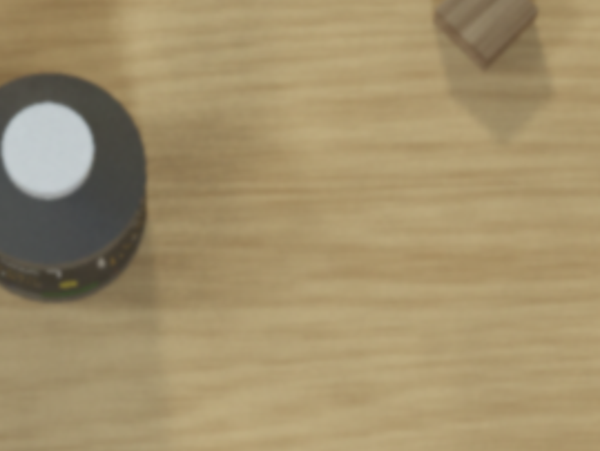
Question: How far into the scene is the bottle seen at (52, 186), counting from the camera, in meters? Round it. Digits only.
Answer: 2.3

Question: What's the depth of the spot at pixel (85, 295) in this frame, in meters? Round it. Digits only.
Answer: 2.4

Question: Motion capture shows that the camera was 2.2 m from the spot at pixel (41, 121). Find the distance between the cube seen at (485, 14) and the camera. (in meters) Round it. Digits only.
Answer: 2.3

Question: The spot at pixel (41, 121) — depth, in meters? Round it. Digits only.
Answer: 2.2

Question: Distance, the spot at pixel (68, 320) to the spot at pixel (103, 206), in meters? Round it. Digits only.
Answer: 0.1

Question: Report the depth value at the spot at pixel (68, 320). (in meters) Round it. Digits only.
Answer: 2.3

